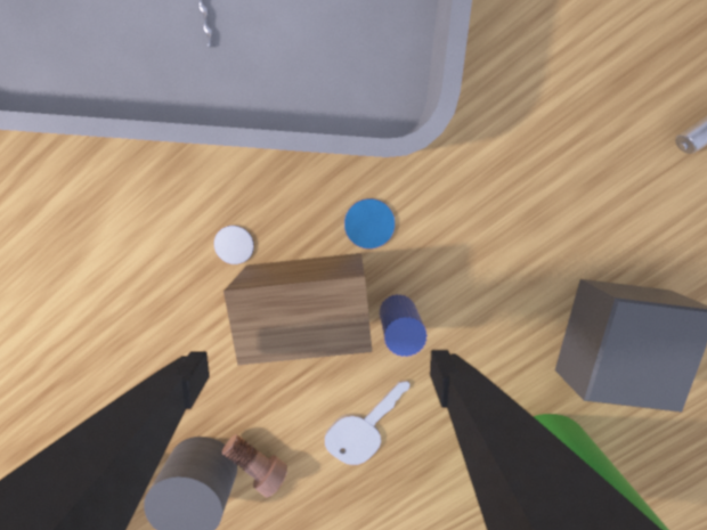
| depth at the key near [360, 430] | 22.3 centimeters |
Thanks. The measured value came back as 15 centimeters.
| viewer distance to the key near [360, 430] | 15 centimeters |
